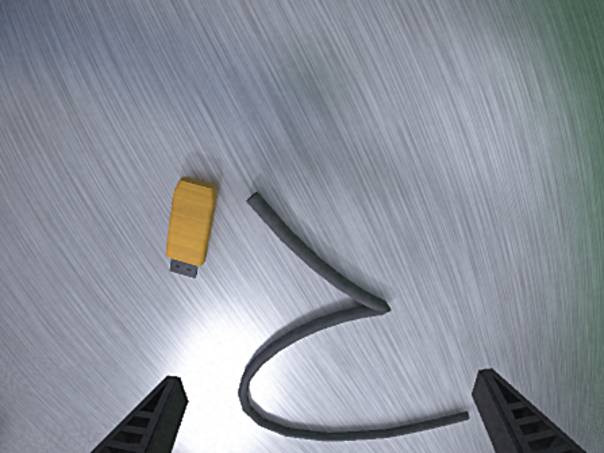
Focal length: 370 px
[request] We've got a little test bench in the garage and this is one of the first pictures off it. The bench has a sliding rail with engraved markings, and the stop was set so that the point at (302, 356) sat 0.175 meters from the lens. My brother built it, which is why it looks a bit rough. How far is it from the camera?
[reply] 0.175 meters
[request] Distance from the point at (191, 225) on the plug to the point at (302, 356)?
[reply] 0.085 meters
